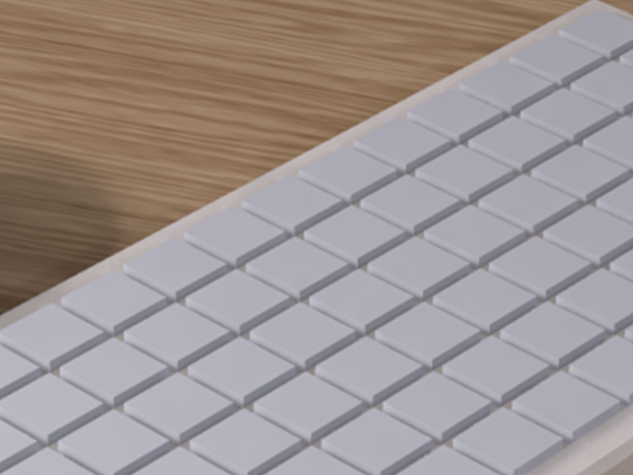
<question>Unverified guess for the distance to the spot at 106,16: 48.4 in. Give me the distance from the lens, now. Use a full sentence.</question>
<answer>The z-distance from the camera to the spot at 106,16 is 35.9 in.</answer>
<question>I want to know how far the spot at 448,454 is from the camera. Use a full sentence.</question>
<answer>The distance from the camera to the spot at 448,454 is 28.4 in.</answer>
